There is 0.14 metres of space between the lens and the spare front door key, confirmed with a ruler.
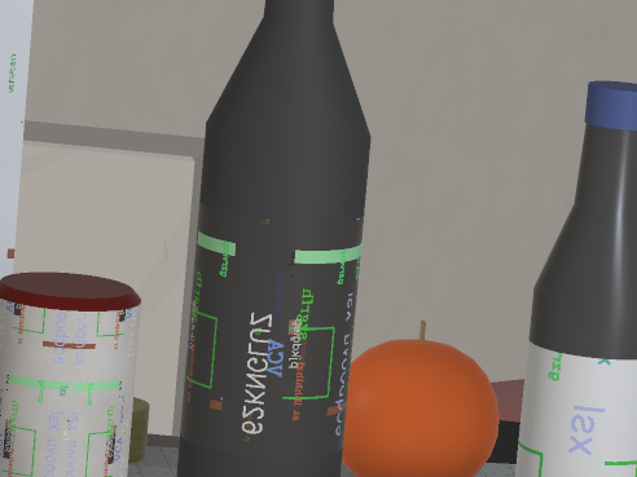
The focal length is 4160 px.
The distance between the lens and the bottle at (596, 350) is 1.81 metres.
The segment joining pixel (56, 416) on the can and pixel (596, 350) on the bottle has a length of 0.24 metres.
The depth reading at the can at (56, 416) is 1.81 metres.
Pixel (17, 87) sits 1.87 metres from the camera.
